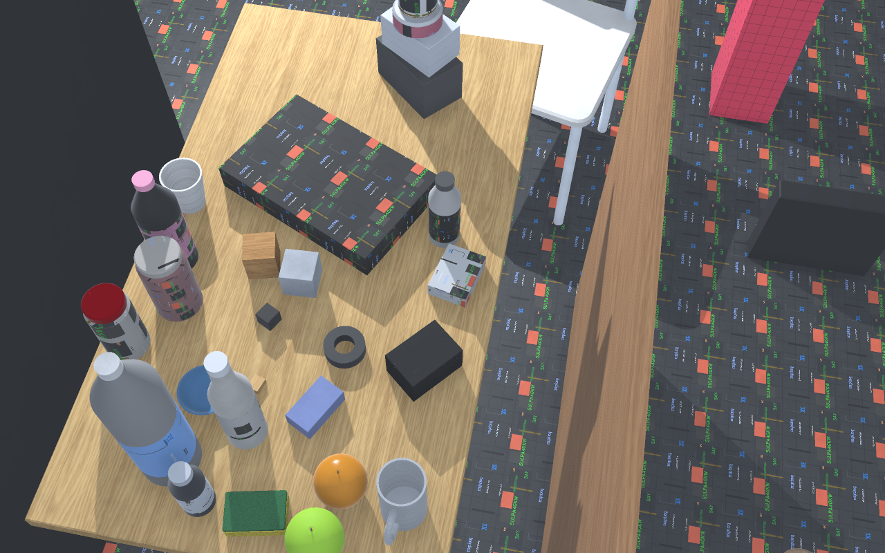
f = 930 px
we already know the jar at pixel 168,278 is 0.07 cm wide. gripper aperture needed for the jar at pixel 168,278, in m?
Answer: Roughly 0.07 metres. The 0.07 cm figure must have the wrong number or unit.
